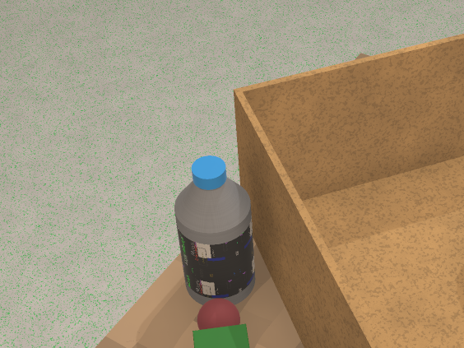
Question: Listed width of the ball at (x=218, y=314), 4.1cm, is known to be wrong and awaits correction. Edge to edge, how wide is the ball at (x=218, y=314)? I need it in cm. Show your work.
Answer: Distance from the camera ~ 77.8 cm
Edge pixels: (198, 315), (237, 310)
Span in the image = sqrt((237 - 198)**2 + (315 - 310)**2) = 39 px
Focal length ~ 850 px
Real span = distance from the camera * span in the image / focal length = 77.8 * 39 / 850 = 3.6 cm
